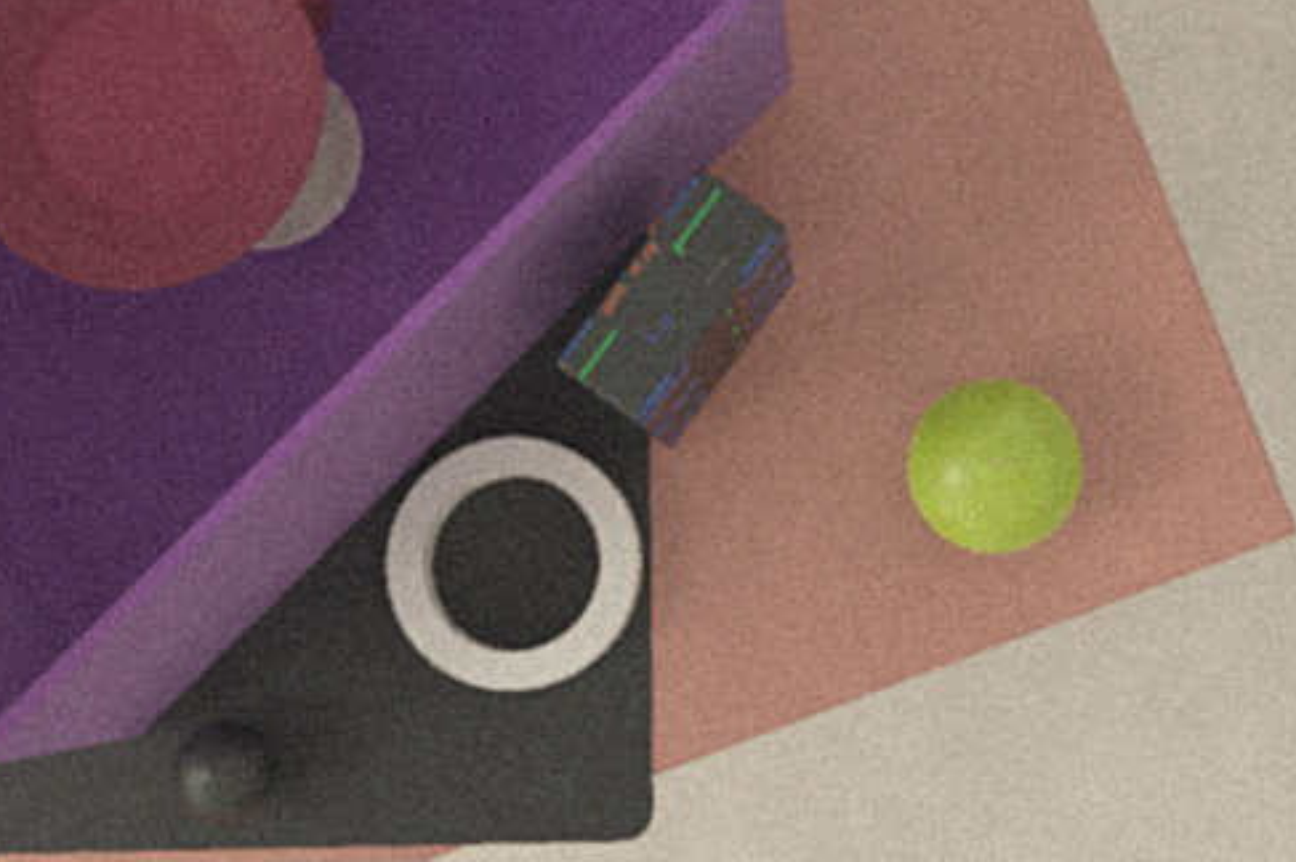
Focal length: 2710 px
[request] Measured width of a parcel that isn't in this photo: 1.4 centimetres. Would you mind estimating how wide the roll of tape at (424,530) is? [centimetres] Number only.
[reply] 10.6
